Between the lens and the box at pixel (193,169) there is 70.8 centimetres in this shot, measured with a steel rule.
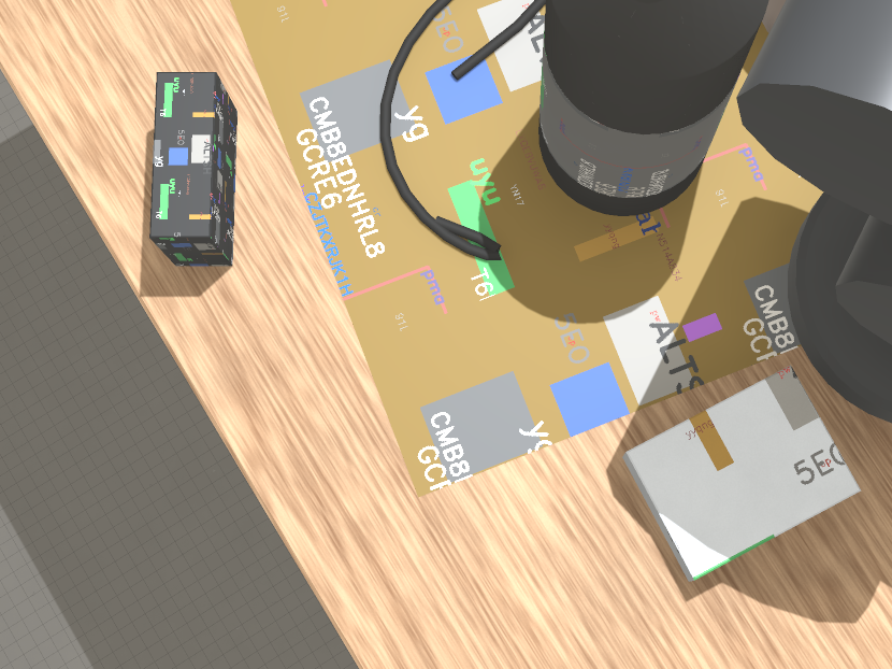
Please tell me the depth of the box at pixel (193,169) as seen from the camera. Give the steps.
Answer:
Depth ≈ 70.8 cm (given)
Answer: 70.8 cm
